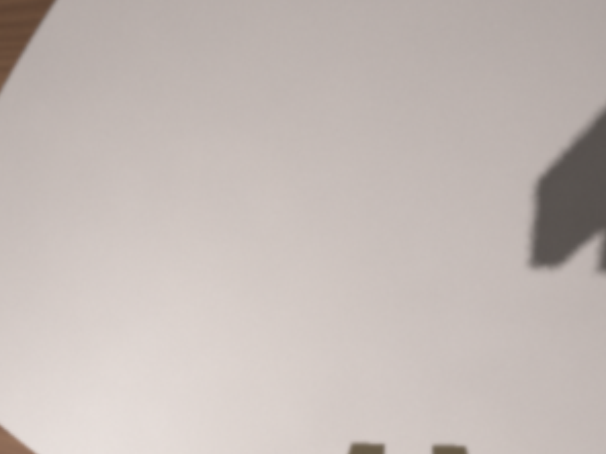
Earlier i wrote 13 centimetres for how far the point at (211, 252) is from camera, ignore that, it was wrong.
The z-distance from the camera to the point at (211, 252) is 13.8 centimetres.
